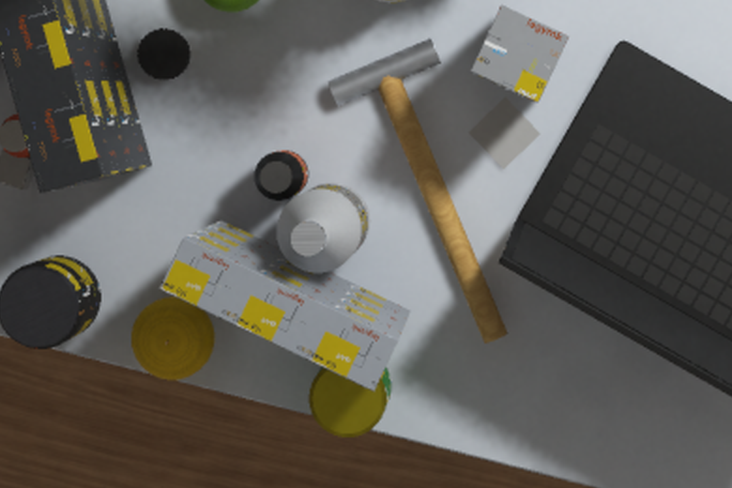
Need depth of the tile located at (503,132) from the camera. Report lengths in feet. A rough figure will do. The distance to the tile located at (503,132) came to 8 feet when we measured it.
8 feet
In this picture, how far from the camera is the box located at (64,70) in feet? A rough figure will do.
roughly 7 feet
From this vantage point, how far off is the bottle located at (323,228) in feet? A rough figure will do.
roughly 7 feet
